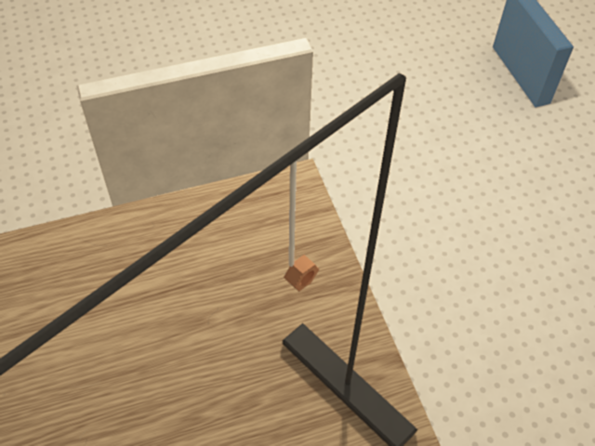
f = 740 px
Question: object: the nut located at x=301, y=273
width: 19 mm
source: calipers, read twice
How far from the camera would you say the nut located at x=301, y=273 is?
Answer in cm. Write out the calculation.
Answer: Real span ~ 1.9 cm (given)
Endpoints: (290, 284), (312, 262)
Apparent span = sqrt((312 - 290)**2 + (284 - 262)**2) = 31 px
Distance = focal length * real span / apparent span = 740 * 1.9 / 31 = 45.4 cm
